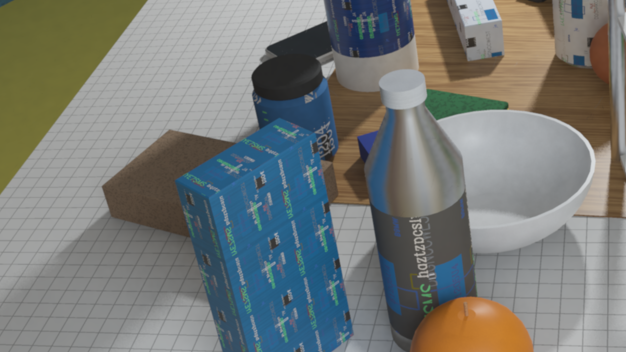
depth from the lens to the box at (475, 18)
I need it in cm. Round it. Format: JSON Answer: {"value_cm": 117}
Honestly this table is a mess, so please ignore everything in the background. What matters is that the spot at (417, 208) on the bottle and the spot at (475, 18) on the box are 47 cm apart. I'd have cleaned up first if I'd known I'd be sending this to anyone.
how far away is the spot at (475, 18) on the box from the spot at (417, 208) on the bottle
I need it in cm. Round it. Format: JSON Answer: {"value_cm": 47}
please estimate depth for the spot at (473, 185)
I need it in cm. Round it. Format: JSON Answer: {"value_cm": 97}
